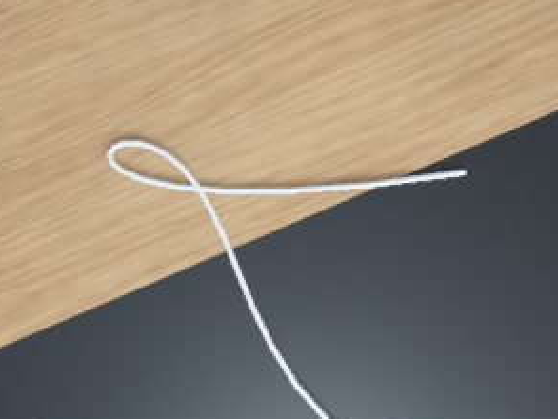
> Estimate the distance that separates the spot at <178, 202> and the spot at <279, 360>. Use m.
0.121 meters
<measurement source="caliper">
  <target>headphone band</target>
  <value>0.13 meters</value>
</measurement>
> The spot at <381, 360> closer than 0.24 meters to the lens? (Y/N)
N
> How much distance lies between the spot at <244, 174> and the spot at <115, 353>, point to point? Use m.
0.143 meters
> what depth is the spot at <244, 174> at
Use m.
0.33 meters
